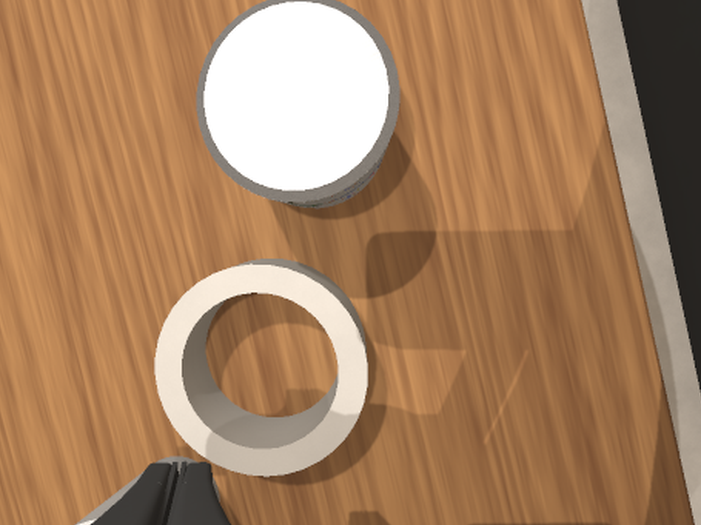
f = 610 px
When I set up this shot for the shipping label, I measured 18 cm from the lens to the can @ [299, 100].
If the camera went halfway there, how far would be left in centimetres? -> Going by the figure you gave, it's 9 cm.
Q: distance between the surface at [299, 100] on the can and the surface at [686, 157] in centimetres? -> 69.3 cm
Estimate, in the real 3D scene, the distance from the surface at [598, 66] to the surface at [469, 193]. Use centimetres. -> 64.6 cm
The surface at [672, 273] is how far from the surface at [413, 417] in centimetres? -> 67.8 cm
